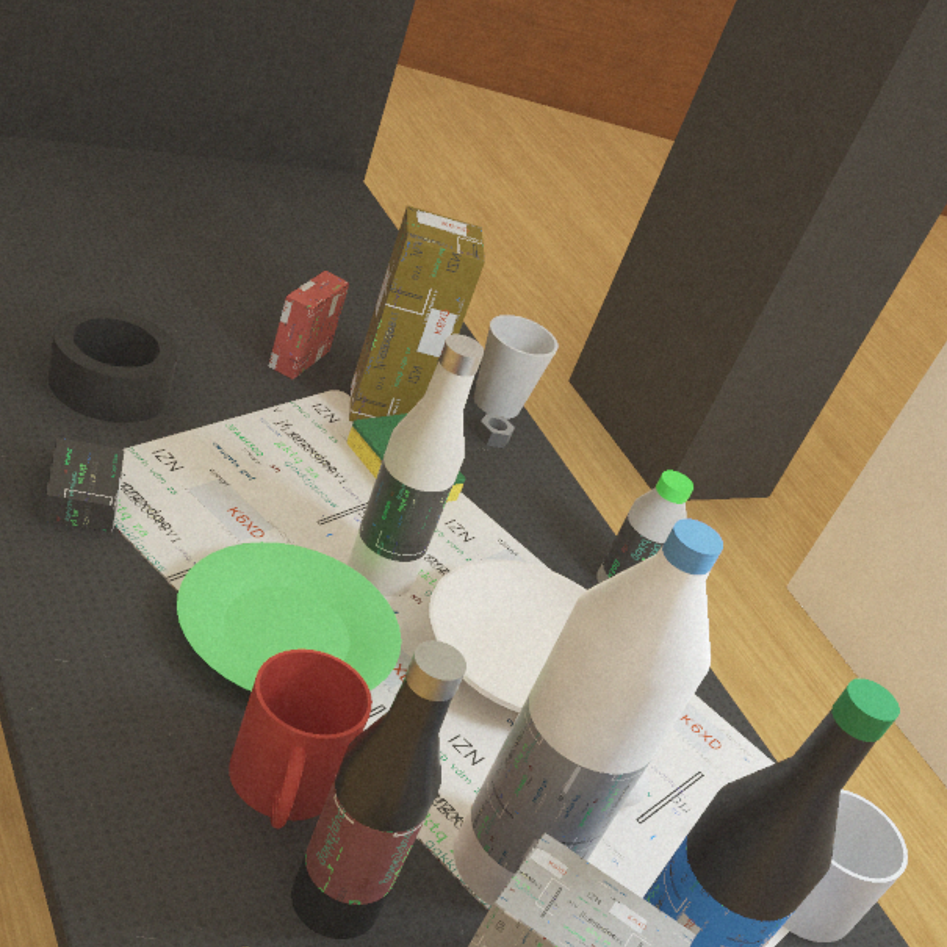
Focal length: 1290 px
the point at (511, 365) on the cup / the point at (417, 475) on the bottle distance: 34 centimetres
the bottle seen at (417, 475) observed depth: 100 centimetres
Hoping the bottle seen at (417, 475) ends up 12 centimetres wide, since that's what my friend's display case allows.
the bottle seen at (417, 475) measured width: 6 centimetres
